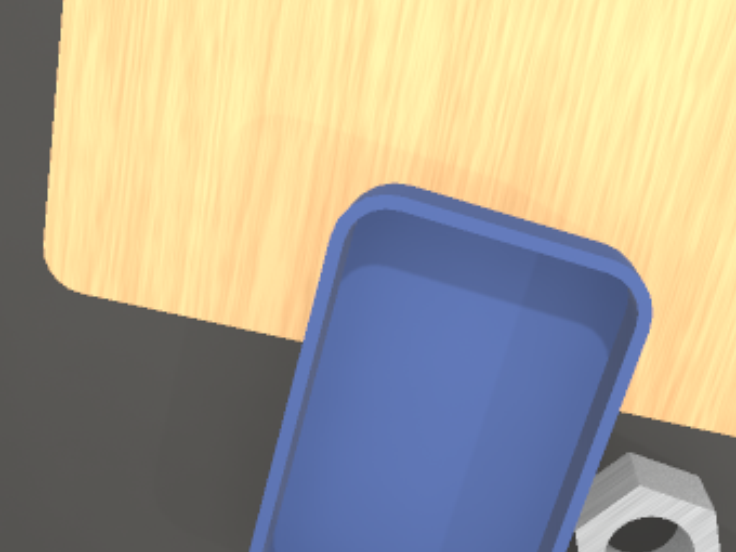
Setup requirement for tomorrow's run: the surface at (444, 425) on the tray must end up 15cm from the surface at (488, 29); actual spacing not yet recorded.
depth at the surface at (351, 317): 24cm.
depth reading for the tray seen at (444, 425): 24cm.
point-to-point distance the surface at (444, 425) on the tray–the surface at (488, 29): 11cm.
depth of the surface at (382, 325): 24cm.
